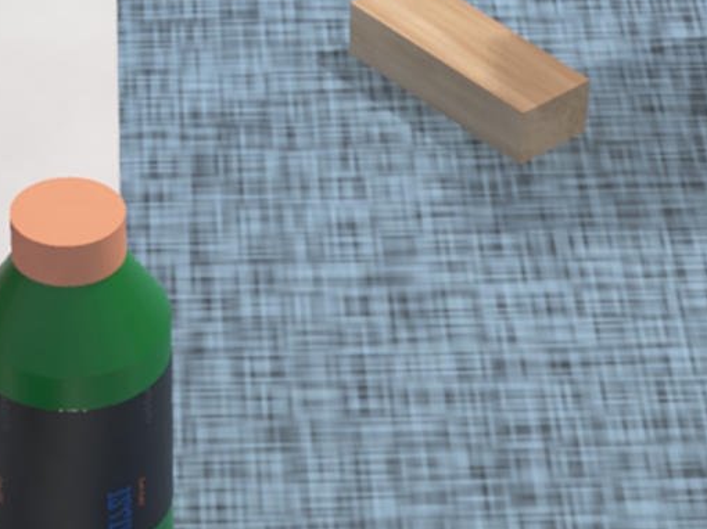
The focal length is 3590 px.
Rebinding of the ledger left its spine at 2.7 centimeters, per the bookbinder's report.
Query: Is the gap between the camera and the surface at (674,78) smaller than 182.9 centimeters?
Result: yes
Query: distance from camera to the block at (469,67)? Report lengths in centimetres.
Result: 114.4 centimeters
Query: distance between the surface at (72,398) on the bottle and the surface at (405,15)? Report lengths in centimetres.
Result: 27.8 centimeters
